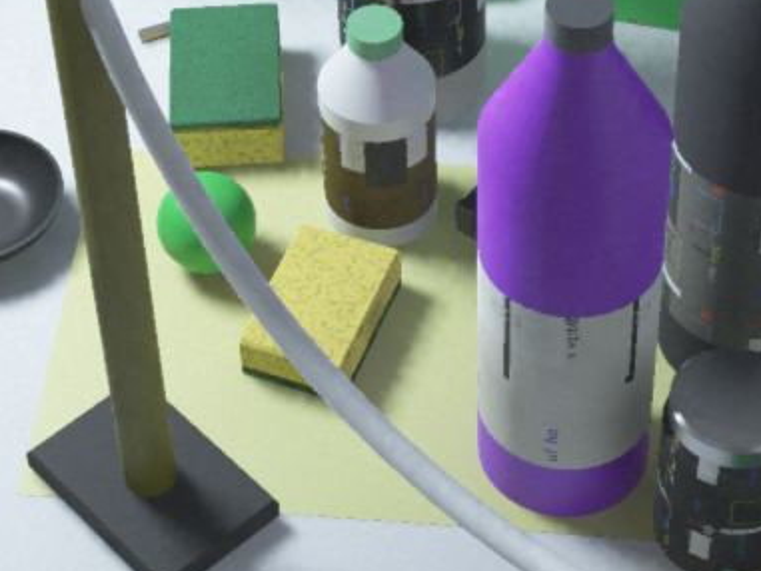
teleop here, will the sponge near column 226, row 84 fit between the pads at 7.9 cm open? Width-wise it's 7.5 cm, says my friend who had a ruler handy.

Yes.

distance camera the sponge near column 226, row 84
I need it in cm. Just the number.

161.4

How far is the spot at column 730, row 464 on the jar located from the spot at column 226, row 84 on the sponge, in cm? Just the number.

47.8

